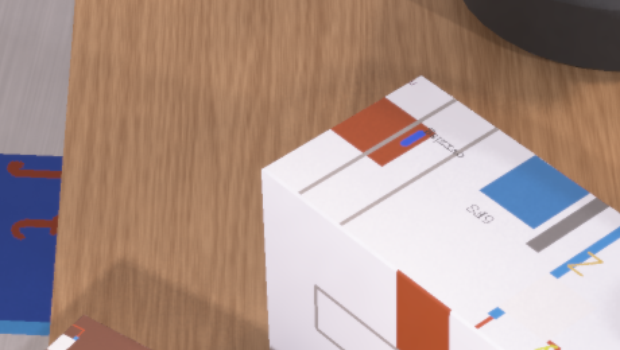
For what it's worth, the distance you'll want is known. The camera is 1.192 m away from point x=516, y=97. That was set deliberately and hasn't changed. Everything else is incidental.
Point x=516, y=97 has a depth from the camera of 1.192 m.
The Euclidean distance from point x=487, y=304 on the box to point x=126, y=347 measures 0.157 m.
